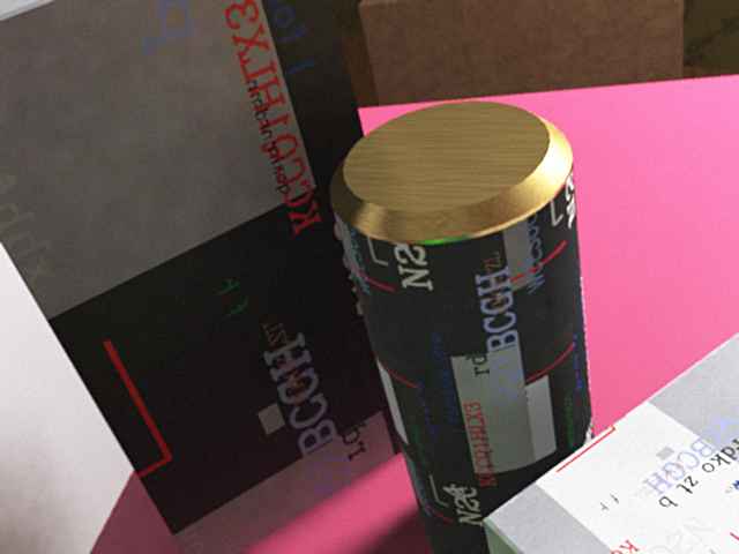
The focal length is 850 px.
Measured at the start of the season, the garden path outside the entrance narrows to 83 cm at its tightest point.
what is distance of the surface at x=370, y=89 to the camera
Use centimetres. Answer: It's roughly 272.2 cm from the lens.
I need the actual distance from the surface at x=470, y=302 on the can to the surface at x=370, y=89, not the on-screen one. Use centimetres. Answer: Around 261.7 cm, point to point.
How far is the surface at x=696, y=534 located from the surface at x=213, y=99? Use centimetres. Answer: roughly 14 cm
